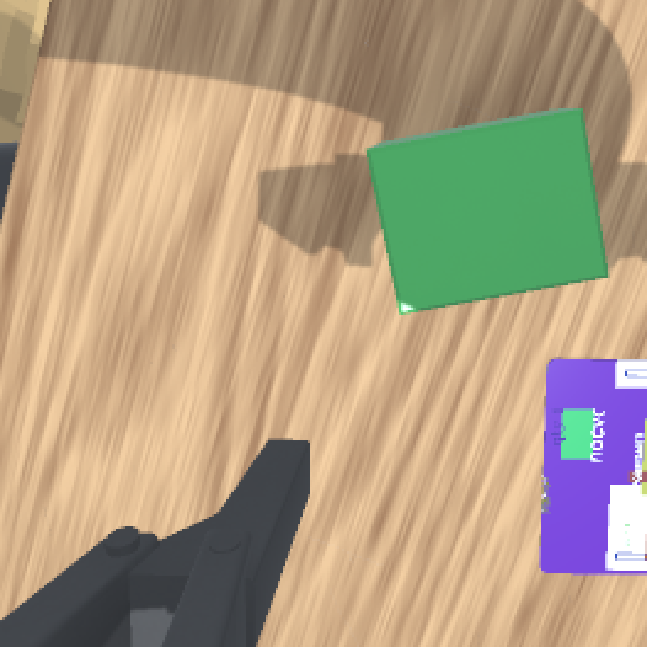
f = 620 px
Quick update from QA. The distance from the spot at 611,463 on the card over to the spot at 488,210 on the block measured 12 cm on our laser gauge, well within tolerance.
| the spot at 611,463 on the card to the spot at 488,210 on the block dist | 12 cm |
